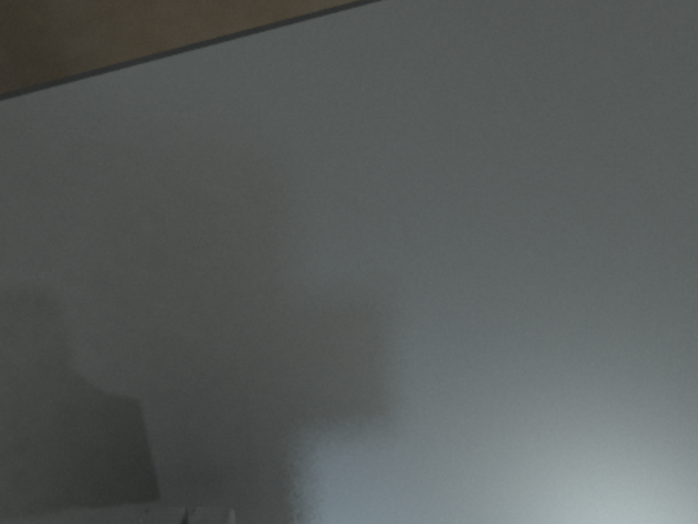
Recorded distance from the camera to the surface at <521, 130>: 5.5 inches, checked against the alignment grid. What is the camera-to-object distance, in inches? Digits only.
5.5
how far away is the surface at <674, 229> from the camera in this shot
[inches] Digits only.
5.6
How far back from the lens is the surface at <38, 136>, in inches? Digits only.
5.1
